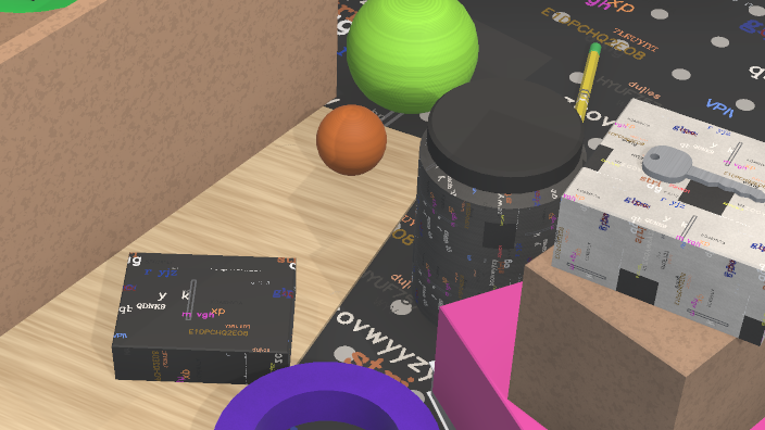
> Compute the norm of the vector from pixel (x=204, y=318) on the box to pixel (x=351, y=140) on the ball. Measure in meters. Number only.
0.161
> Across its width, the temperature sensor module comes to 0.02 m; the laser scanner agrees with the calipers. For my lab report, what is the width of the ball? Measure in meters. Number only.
0.041
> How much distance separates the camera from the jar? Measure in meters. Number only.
0.811
